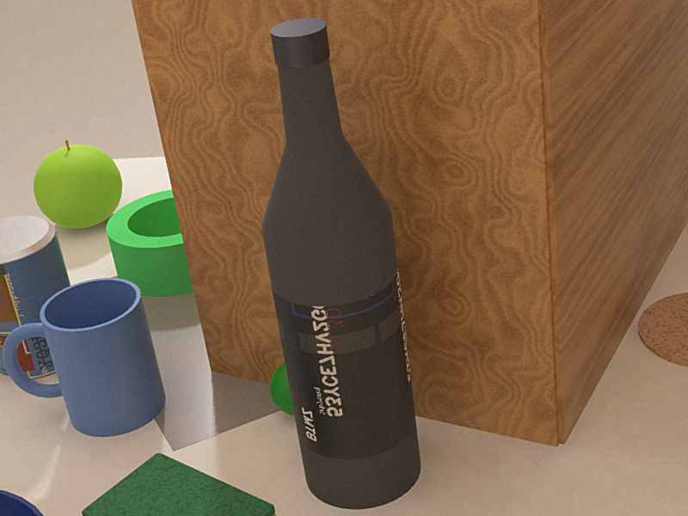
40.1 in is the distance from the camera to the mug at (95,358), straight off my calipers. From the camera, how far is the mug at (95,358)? 40.1 in
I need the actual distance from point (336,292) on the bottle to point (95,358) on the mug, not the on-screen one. about 11.3 in
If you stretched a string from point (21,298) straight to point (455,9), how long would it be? about 20.8 in
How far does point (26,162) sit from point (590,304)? about 120.6 in
